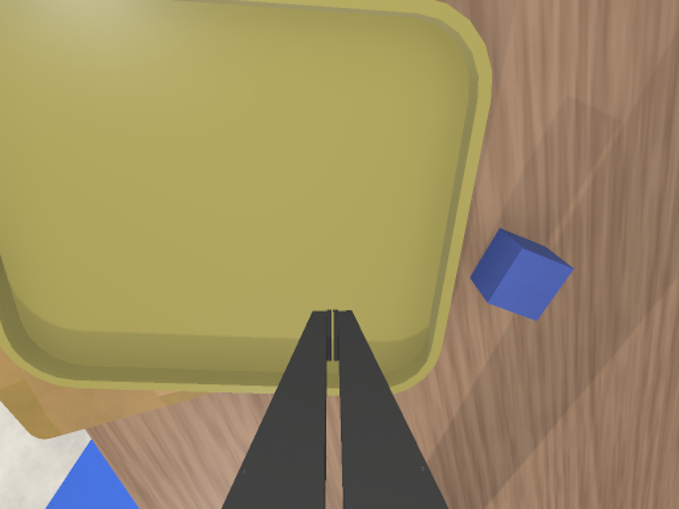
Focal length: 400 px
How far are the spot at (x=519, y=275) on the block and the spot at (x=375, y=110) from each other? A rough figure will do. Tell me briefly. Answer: Around 13 cm.
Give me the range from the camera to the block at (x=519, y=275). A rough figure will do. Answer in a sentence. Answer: The block at (x=519, y=275) sits about 24 cm away.
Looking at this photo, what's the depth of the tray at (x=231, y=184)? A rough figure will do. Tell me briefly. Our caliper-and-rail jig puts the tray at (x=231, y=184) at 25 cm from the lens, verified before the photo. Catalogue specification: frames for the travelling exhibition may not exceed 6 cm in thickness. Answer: 25 cm, as you mentioned.
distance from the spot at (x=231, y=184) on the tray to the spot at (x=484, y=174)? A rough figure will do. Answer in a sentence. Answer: It comes to 16 cm.
